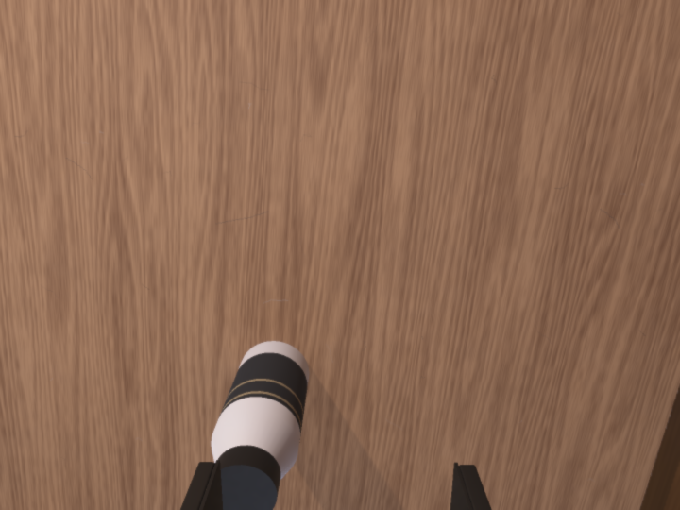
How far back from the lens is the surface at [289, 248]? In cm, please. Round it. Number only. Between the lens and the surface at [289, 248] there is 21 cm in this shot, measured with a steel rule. 21
